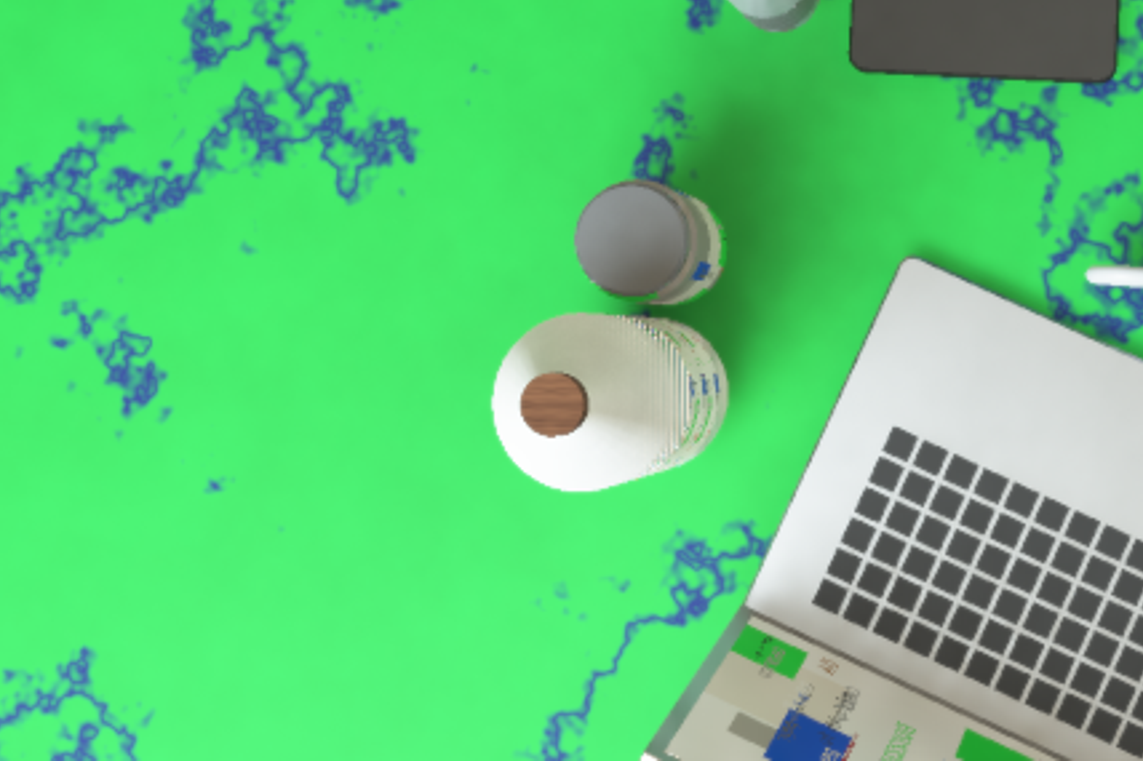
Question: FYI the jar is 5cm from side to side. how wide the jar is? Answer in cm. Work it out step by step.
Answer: Actual size ≈ 5.0 cm (from the question)
There's nothing to calculate: the width is 5.0 cm.
